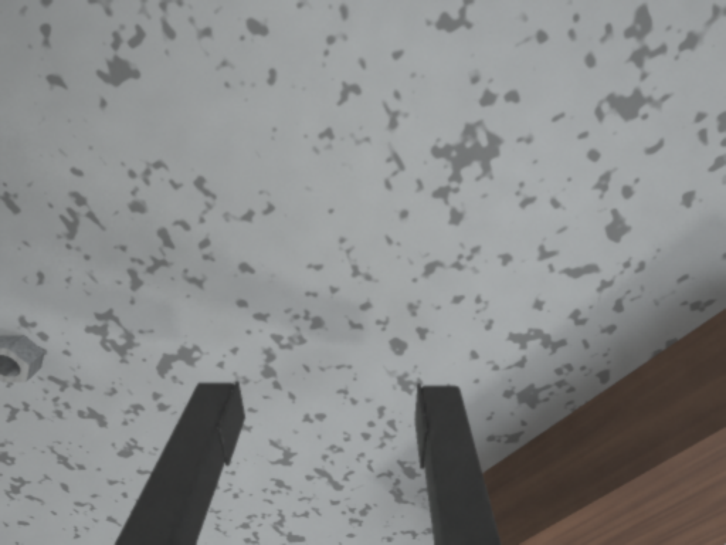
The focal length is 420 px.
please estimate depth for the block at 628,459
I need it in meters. 0.114 meters
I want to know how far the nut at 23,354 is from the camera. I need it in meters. 0.124 meters
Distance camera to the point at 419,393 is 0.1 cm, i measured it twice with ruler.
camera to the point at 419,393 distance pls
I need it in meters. About 0.101 meters, going by the photo. Is 0.1 cm a typo?
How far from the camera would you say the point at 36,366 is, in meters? 0.129 meters
